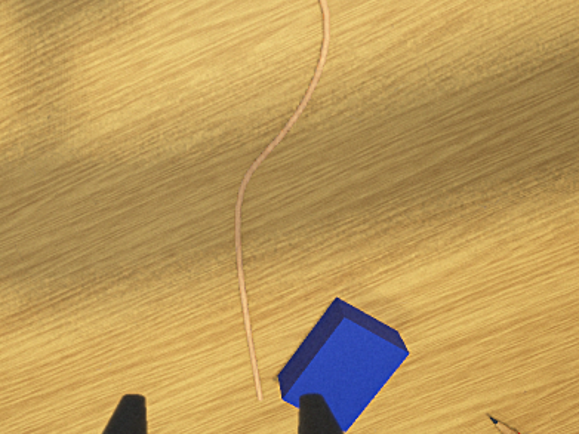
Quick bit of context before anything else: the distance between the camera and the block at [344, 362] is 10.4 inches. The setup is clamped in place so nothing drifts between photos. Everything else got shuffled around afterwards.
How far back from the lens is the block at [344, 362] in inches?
The depth is 10.4 inches.

